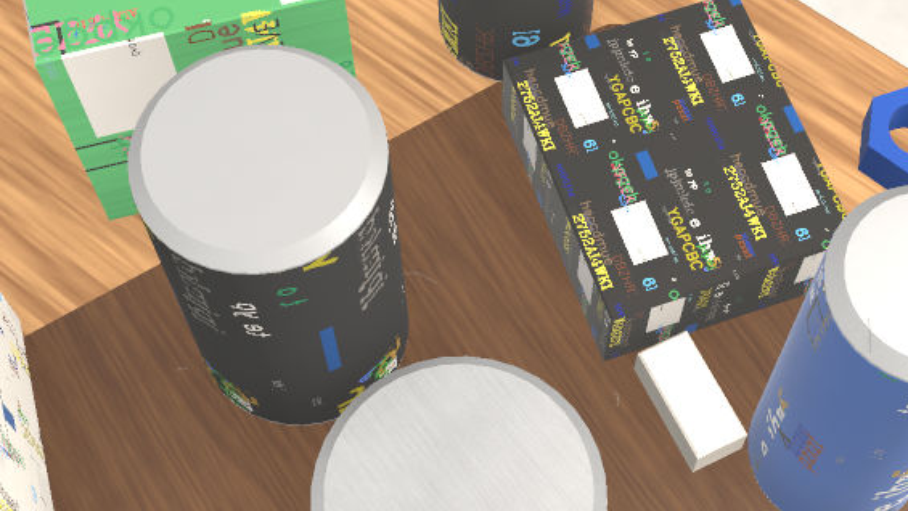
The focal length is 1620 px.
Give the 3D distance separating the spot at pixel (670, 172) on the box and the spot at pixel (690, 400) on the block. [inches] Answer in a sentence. Taking depth into account, the spot at pixel (670, 172) on the box and the spot at pixel (690, 400) on the block are 2.8 inches apart.
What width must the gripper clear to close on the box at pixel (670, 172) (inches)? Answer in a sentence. Measured across, the box at pixel (670, 172) comes to 3.4 inches.
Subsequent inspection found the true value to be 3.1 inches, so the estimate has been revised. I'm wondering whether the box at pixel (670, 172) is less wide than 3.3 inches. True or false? True.
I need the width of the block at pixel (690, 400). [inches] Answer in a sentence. The true width of the block at pixel (690, 400) is 0.7 inches.
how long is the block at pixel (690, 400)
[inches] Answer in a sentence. The overall length of the block at pixel (690, 400) works out to 1.4 inches.
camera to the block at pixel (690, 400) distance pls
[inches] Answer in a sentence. The z-distance from the camera to the block at pixel (690, 400) is 17.7 inches.
